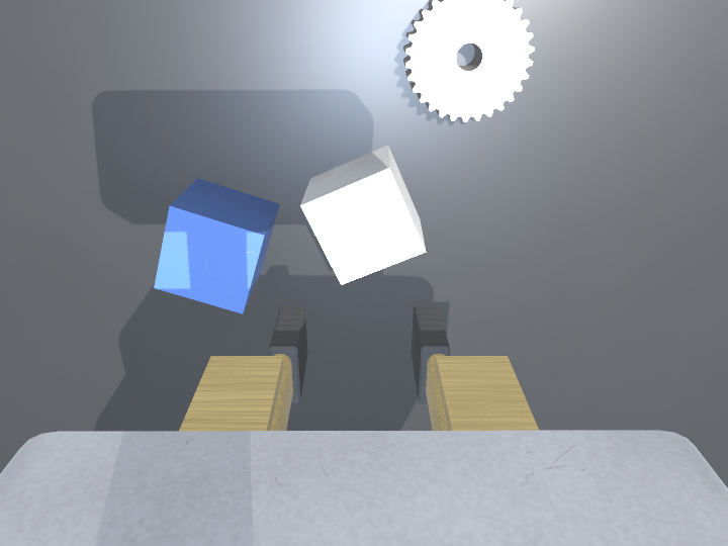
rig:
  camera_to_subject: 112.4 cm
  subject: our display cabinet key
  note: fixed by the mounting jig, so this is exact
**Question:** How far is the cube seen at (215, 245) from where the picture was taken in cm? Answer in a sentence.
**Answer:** The z-distance from the camera to the cube seen at (215, 245) is 17.2 cm.

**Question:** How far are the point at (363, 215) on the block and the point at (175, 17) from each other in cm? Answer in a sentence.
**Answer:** Measured in 3D, the distance from the point at (363, 215) on the block to the point at (175, 17) is 8.4 cm.

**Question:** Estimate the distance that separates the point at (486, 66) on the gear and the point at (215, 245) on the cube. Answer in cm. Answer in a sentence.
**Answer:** As the crow flies, the point at (486, 66) on the gear to the point at (215, 245) on the cube is 9.6 cm.

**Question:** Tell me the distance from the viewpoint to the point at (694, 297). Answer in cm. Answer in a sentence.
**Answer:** The camera sees the point at (694, 297) at a depth of 20.9 cm.

